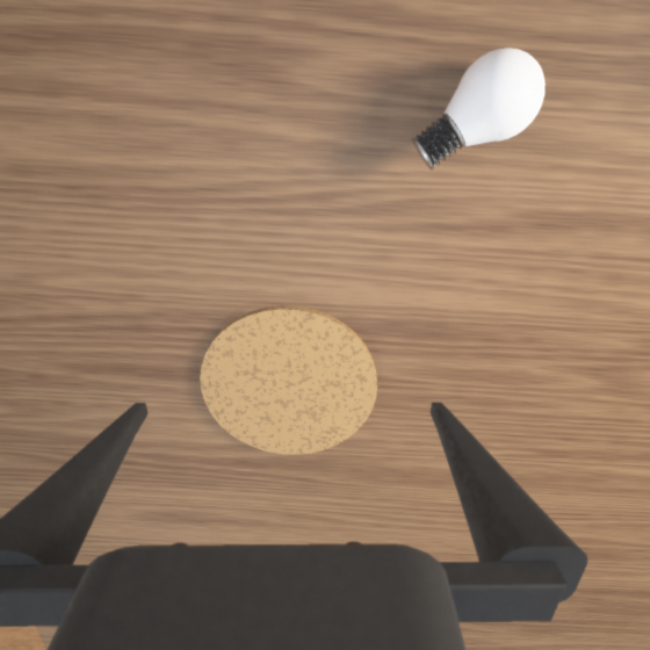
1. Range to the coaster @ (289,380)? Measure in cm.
The coaster @ (289,380) has a depth from the camera of 21.8 cm.
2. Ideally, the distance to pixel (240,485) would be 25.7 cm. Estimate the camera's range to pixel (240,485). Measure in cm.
The z-distance from the camera to pixel (240,485) is 25.9 cm.
